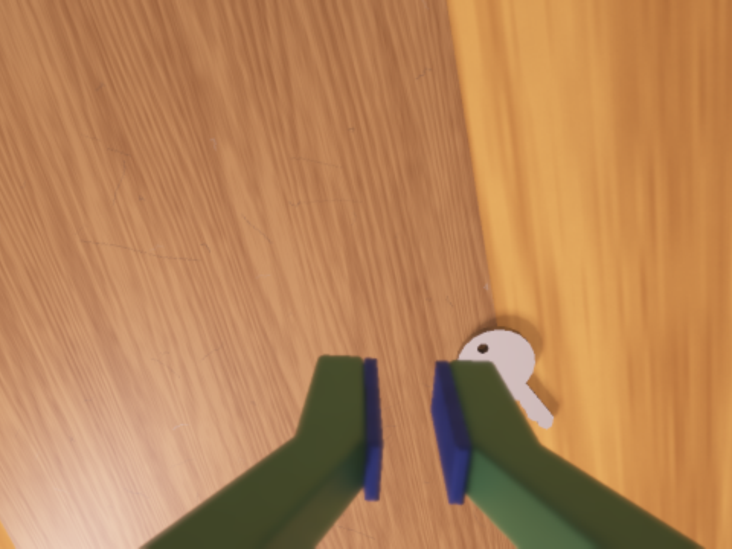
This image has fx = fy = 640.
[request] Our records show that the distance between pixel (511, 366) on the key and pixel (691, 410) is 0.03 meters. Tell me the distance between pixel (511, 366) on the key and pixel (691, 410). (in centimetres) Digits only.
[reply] 3
